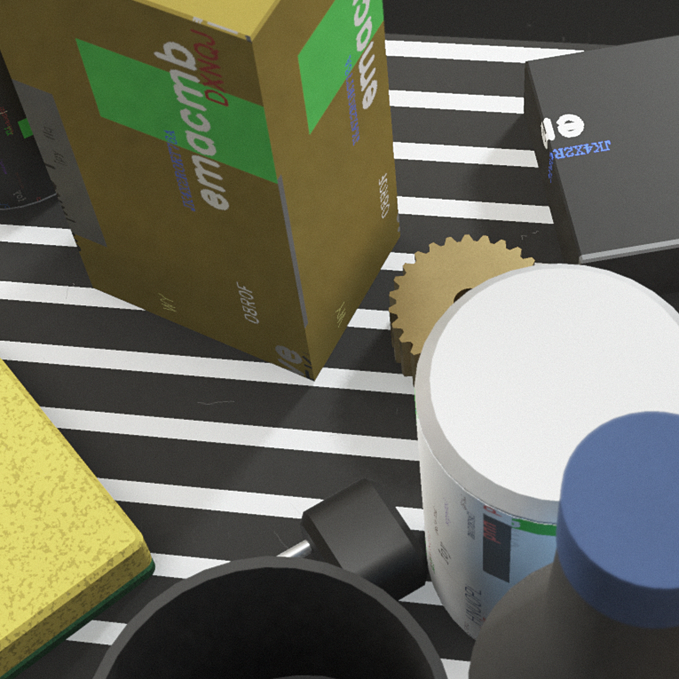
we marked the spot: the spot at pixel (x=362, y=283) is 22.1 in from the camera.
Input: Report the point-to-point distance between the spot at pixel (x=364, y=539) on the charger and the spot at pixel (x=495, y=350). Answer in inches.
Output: Approx. 3.9 in.
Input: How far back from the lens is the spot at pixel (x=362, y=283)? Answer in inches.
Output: 22.1 in.
